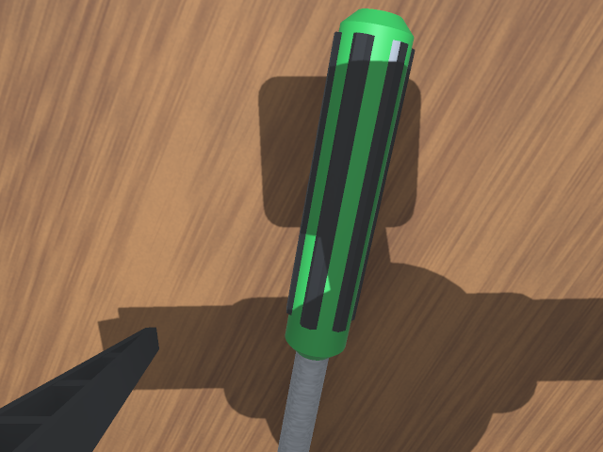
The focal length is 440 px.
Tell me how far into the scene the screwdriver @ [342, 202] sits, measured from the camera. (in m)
0.091 m.
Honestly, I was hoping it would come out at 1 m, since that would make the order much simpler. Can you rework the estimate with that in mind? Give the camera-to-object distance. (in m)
0.091 m.
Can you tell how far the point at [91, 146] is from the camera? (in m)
0.107 m.
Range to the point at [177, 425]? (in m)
0.129 m.
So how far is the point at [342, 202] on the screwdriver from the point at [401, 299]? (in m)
0.038 m.
